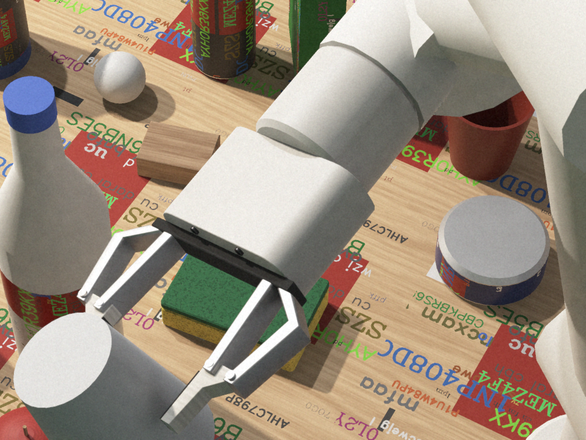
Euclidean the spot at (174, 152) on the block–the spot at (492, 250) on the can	10.4 in
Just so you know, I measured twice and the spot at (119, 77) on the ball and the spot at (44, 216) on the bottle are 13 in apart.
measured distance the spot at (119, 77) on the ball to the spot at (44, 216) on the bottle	13 in
